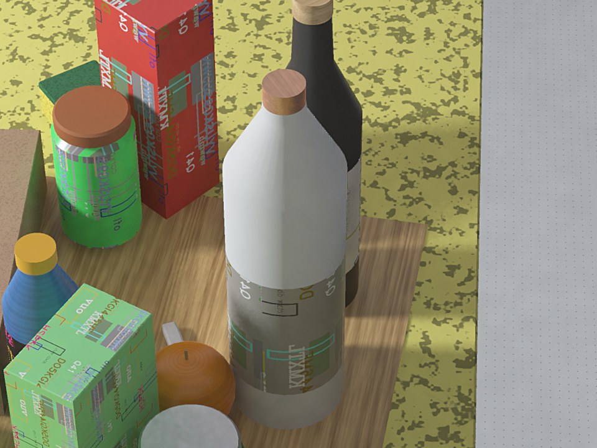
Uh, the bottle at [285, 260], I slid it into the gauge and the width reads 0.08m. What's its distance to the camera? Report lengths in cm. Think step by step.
Actual size: about 8.0 cm (as stated)
Edge pixels: (225, 249), (346, 249)
Size in the image = 346 - 225 = 121 px
Focal length: about 2130 px
Depth = focal length * actual size / size in the image = 2130 * 8.0 / 121 = 140.8 cm
